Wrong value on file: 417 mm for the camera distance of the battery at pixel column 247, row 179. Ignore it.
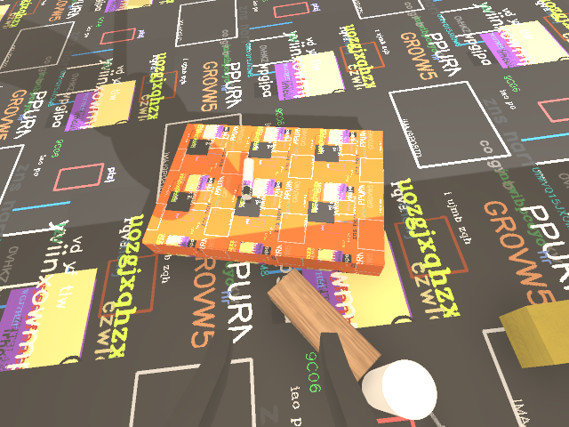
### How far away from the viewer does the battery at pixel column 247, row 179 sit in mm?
305 mm

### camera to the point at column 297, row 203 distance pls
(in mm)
299 mm

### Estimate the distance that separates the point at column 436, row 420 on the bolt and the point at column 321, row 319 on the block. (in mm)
106 mm

